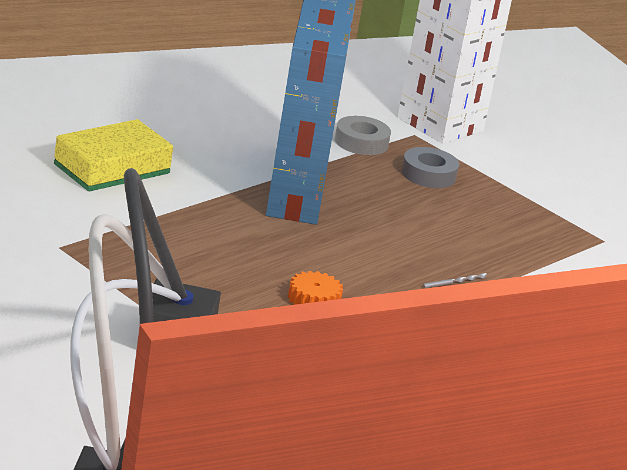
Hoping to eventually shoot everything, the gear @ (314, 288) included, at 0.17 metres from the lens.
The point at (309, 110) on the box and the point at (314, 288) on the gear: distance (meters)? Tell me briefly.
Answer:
I'd say 0.2 metres.
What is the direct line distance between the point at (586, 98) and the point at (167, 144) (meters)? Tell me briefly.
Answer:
About 0.62 metres.
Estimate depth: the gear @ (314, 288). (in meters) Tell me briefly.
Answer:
Around 1.88 metres.
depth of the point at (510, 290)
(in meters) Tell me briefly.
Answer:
I'd estimate 1.34 metres.
